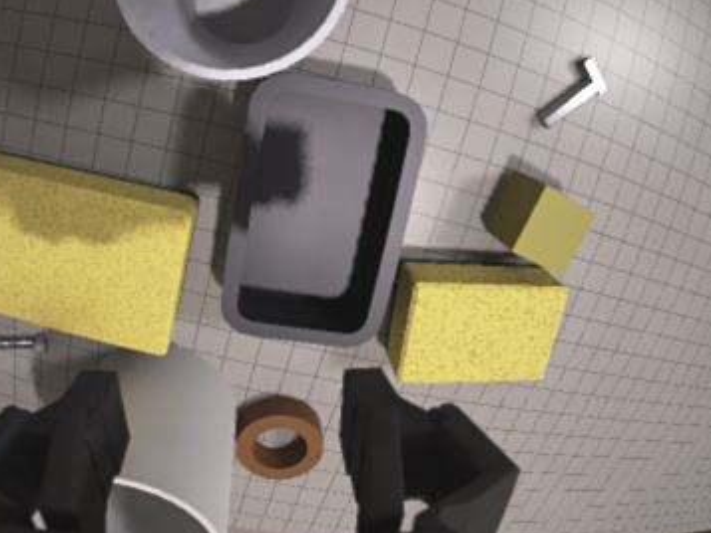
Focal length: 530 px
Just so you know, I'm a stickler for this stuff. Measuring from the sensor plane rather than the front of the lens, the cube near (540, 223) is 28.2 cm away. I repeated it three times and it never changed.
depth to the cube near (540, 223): 28.2 cm.
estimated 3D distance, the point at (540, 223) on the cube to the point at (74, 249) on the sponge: 24.9 cm.
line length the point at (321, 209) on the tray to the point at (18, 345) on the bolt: 21.6 cm.
